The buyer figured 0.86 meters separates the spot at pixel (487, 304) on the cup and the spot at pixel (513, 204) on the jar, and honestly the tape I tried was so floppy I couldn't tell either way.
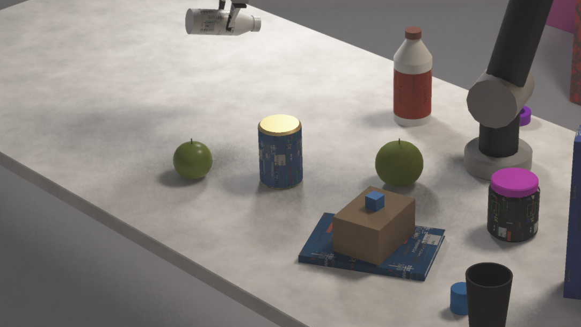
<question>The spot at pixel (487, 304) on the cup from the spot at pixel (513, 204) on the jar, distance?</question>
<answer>0.31 meters</answer>
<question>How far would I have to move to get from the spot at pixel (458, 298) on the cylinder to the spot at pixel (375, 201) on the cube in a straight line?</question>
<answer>0.22 meters</answer>
